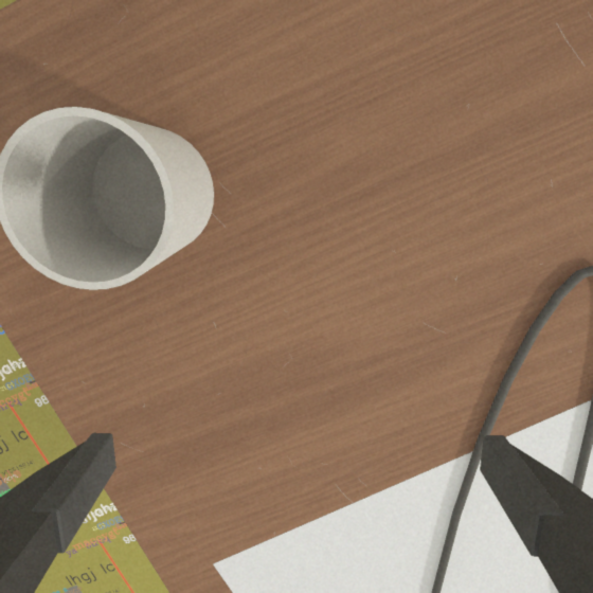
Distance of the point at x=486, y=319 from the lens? 27.4 centimeters.
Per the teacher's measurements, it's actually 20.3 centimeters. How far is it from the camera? 20.3 centimeters.
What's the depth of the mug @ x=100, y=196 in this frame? 18.9 centimeters.
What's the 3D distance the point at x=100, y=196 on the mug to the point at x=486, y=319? 16.9 centimeters.
